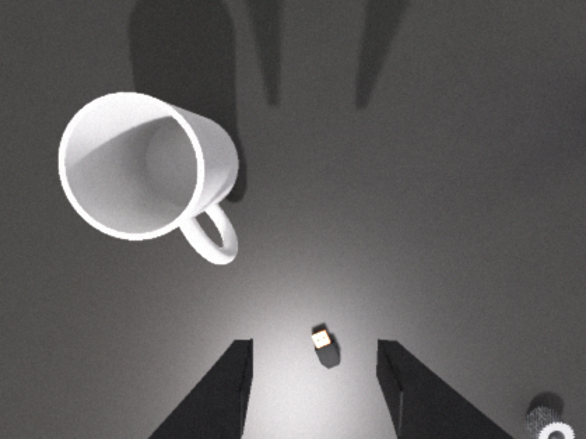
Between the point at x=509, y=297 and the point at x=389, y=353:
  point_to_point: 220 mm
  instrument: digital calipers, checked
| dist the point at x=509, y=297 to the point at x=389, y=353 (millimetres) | 220 |
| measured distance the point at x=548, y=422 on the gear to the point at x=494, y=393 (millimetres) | 42 |
